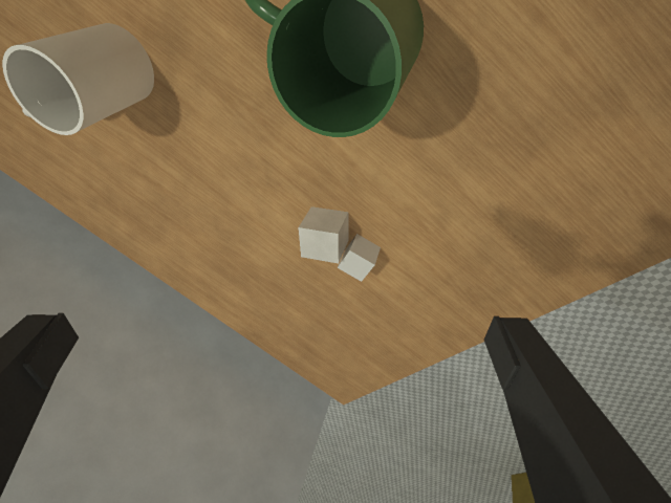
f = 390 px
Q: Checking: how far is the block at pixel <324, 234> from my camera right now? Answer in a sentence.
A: The camera is 37.7cm from the block at pixel <324, 234>.
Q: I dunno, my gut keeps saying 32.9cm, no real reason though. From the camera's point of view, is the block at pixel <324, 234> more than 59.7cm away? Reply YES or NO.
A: NO.
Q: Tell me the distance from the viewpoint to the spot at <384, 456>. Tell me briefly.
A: About 246cm.
